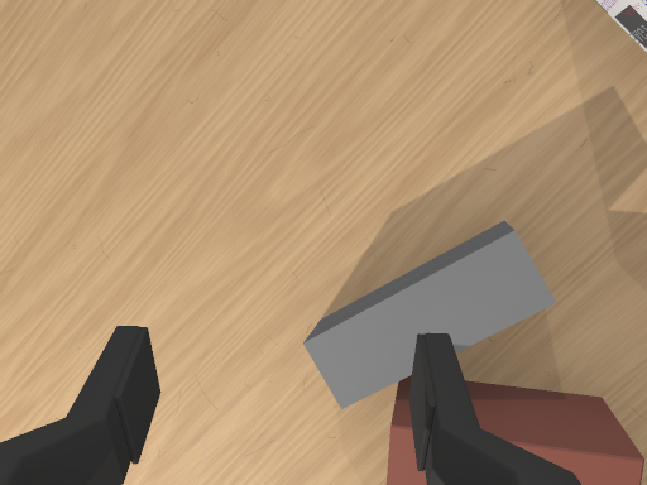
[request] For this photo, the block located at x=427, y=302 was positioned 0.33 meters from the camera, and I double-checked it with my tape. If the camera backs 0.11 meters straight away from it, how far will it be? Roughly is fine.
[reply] 0.44 meters.
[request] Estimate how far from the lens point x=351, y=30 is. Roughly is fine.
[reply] Approximately 0.37 meters.
